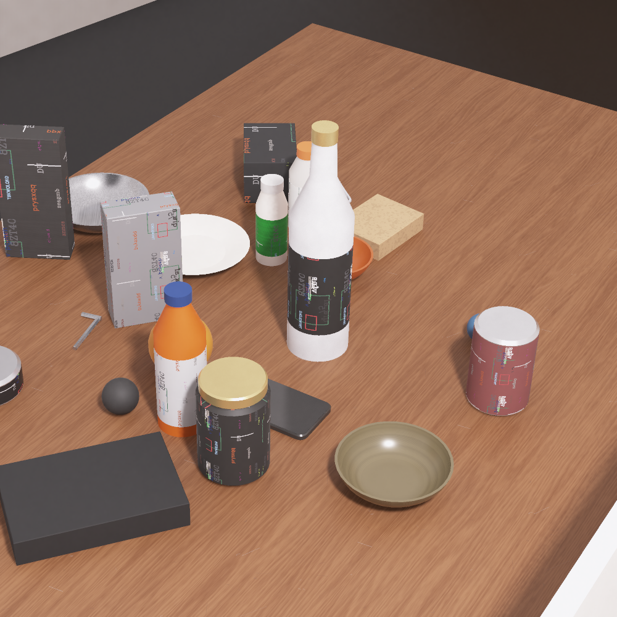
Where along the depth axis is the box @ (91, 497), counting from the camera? about 1.41 meters
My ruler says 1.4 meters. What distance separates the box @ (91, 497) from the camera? 1.4 meters
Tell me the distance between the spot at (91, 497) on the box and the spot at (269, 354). about 0.34 meters
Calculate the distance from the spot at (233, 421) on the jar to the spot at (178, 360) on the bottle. about 0.1 meters
